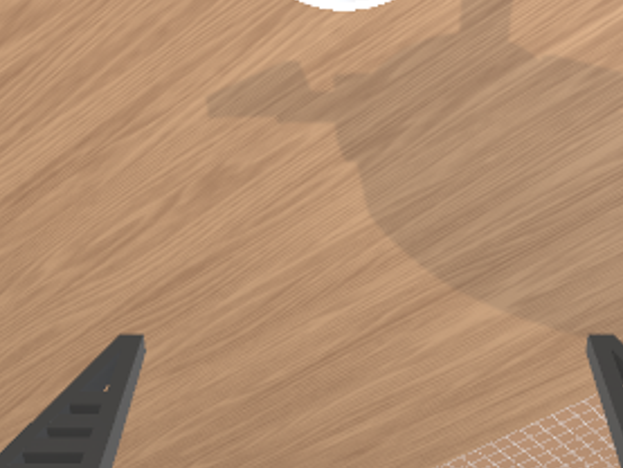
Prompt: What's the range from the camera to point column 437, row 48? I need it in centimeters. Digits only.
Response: 41.4

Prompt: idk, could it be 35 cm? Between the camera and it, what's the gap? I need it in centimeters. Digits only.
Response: 41.4

